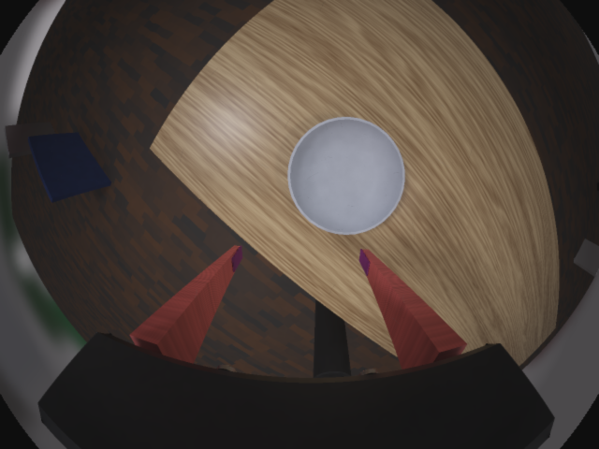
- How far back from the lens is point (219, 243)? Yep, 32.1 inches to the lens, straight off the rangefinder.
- 32.1 inches.
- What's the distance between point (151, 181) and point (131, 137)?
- 9.8 inches.
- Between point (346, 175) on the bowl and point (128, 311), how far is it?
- 63.8 inches.
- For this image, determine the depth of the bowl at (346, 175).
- 8.2 inches.
